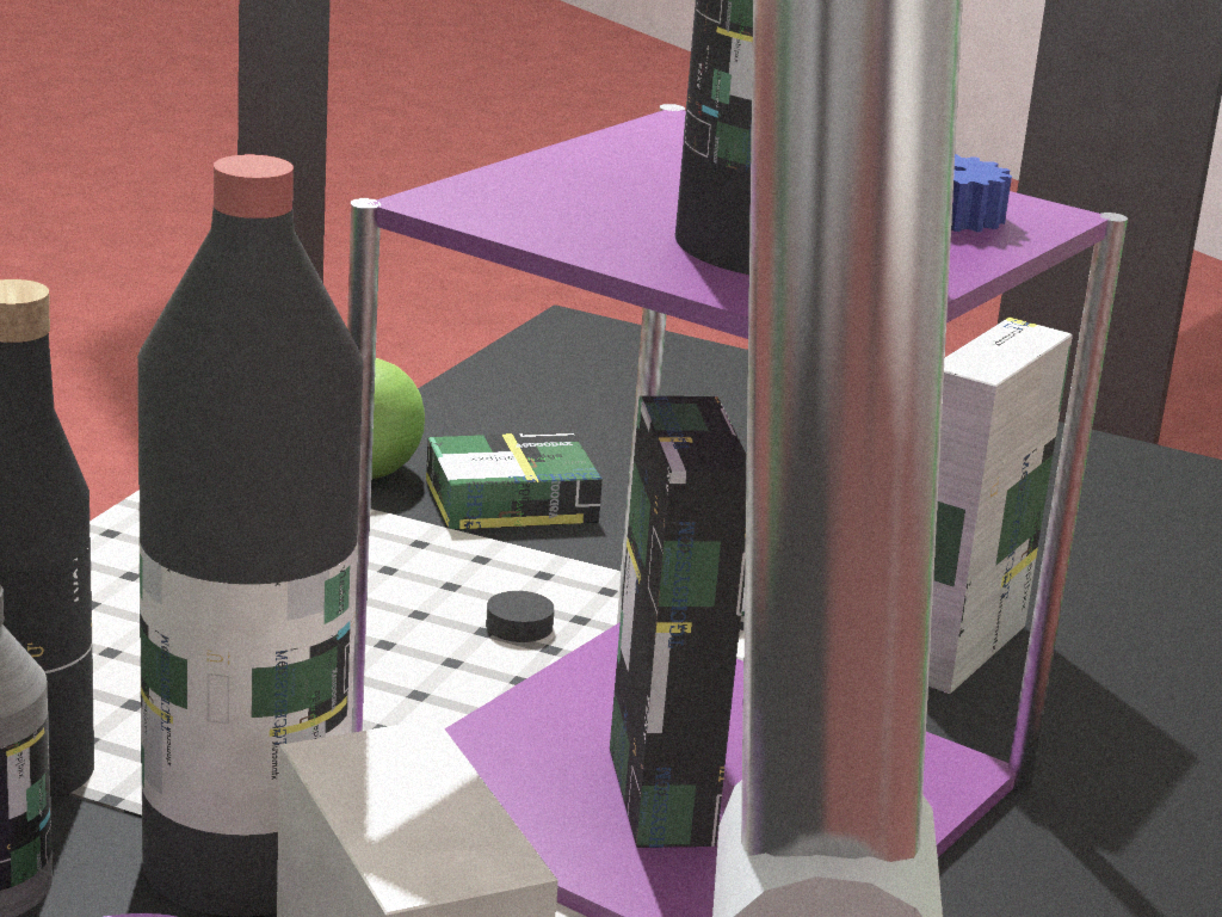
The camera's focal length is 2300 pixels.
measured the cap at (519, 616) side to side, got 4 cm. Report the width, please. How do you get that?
Real size ≈ 4.0 cm (from the question)
So the width is 4.0 cm.
